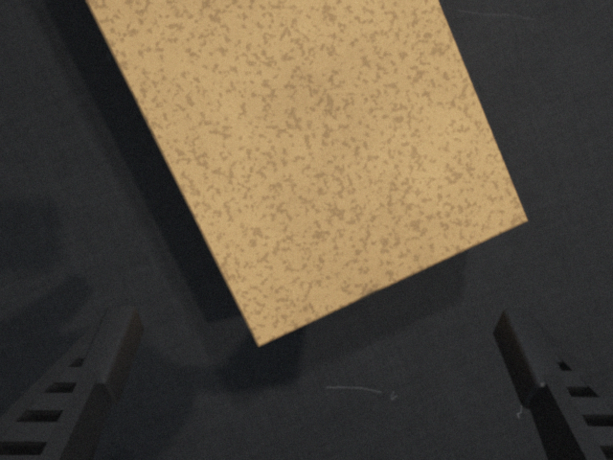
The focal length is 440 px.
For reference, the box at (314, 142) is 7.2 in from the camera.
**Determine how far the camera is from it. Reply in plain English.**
The distance between the lens and the box at (314, 142) is 7.2 in.

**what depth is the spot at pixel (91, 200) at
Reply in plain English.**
The distance between the lens and the spot at pixel (91, 200) is 9.4 in.

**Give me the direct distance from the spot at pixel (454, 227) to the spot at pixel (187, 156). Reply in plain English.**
From the spot at pixel (454, 227) to the spot at pixel (187, 156) it is 4.6 in.

